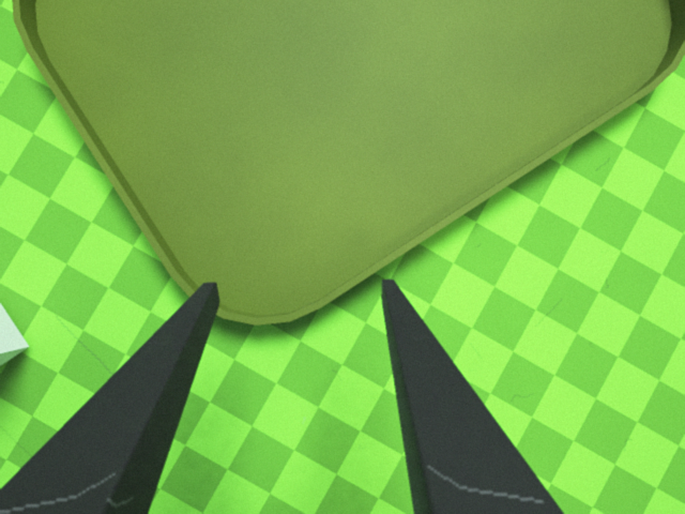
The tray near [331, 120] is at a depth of 16 cm.
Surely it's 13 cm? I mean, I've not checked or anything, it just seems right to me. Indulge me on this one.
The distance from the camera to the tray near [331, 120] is 16 cm.
